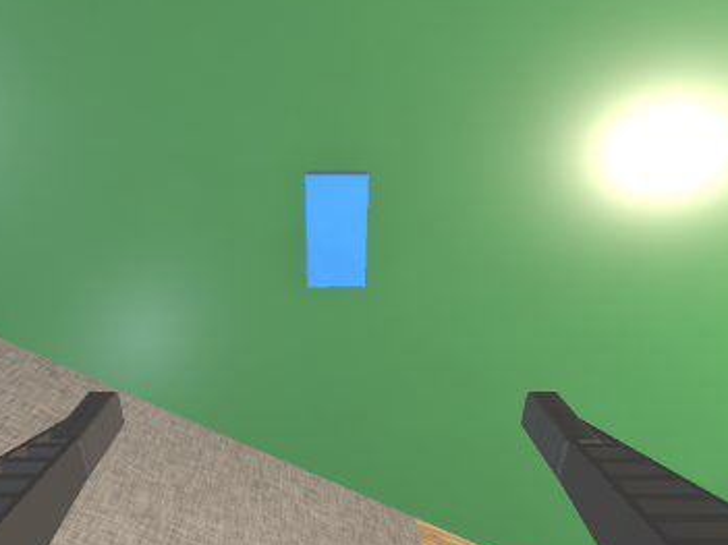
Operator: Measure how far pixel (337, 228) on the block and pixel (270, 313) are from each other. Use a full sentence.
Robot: Taking depth into account, pixel (337, 228) on the block and pixel (270, 313) are 3.8 inches apart.
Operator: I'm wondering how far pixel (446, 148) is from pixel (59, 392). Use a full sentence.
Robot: Measured in 3D, the distance from pixel (59, 392) to pixel (446, 148) is 28.6 inches.
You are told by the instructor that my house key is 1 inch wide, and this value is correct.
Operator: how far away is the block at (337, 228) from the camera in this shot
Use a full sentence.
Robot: The range from the camera to the block at (337, 228) is 13.7 inches.
